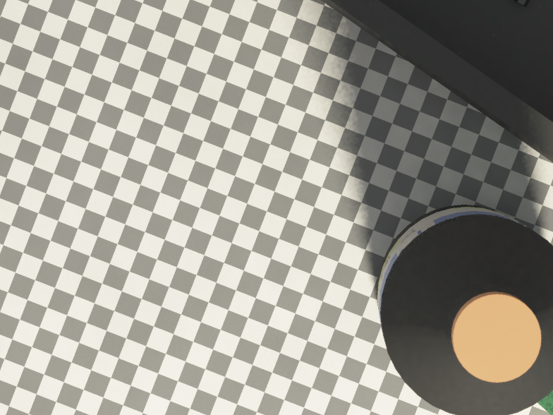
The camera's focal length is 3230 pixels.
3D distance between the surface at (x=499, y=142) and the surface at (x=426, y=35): 4 inches.
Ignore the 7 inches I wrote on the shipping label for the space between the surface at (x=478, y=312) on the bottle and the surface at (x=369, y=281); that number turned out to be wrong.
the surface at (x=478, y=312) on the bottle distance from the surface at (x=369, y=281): 12 inches.
